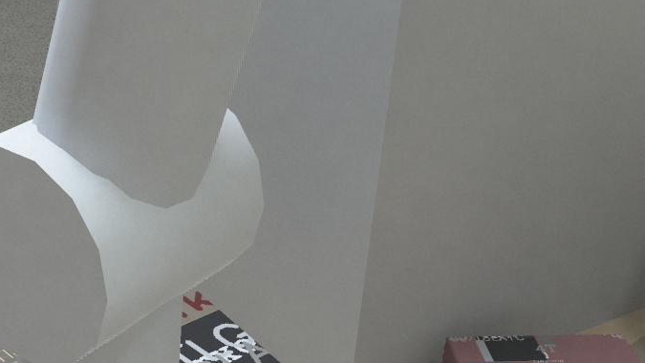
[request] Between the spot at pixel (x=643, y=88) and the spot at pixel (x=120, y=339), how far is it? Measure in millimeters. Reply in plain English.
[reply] I get 336 millimetres.
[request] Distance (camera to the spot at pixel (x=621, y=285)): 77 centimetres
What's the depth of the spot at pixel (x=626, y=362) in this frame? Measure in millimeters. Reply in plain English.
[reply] The depth is 674 millimetres.
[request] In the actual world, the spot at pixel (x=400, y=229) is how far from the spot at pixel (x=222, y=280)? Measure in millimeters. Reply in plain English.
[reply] It comes to 139 millimetres.
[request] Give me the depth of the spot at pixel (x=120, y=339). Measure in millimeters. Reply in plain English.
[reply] The depth is 479 millimetres.
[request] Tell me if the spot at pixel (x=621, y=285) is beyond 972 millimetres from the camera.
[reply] No.
